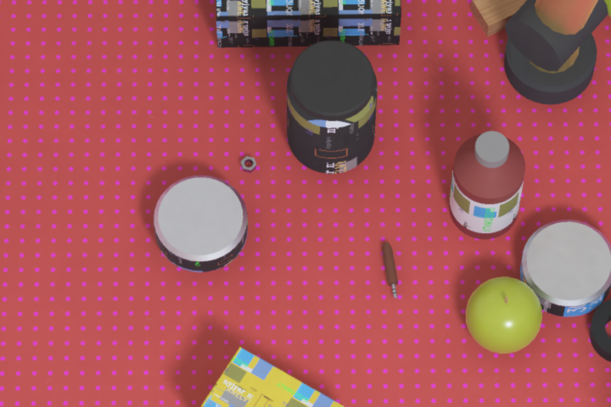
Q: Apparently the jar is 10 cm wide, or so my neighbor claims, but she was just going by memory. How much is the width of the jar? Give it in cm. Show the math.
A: Depth ≈ 290.6 cm
Endpoints: (287, 107), (376, 107)
Apparent size = 376 - 287 = 89 px
Focal length ≈ 3240 px
Real size = depth * apparent size / focal length = 290.6 * 89 / 3240 = 8.0 cm
